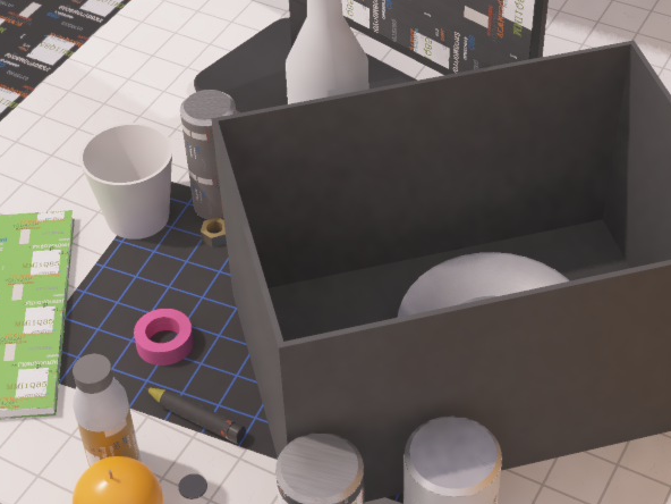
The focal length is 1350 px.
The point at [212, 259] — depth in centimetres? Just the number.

132.4

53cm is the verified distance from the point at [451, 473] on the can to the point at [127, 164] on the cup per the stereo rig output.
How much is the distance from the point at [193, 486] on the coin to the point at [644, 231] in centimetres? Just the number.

47.5

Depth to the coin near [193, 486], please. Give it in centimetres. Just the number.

114.8

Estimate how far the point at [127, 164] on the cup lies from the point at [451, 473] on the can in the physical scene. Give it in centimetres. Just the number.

53

